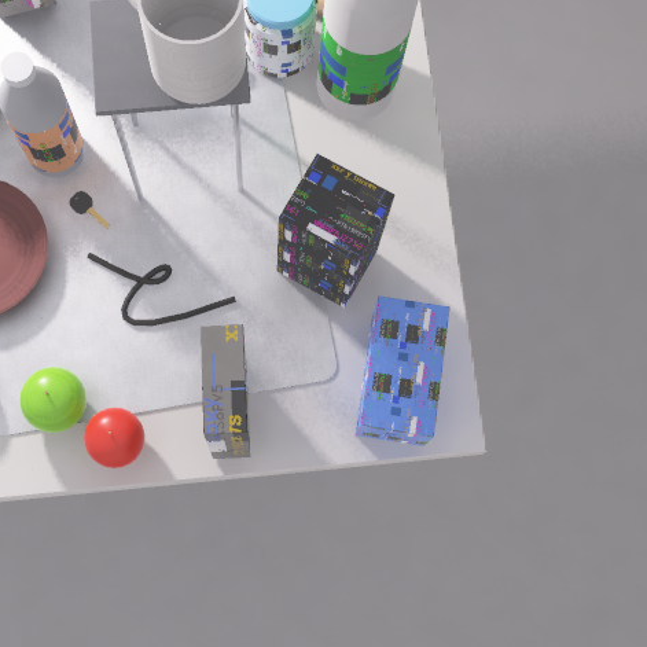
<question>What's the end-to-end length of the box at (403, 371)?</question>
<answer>14 centimetres</answer>
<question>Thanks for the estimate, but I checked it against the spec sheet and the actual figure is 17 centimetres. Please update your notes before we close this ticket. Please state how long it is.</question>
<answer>17 centimetres</answer>
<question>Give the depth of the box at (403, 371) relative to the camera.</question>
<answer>135 centimetres</answer>
